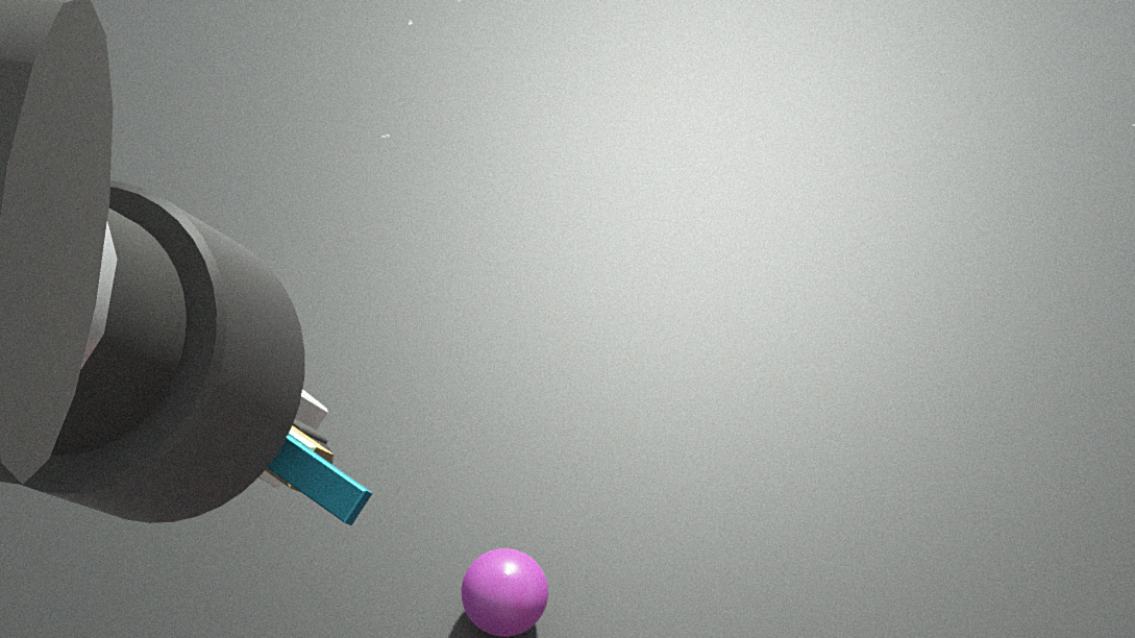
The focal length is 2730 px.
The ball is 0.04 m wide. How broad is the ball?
0.04 m.
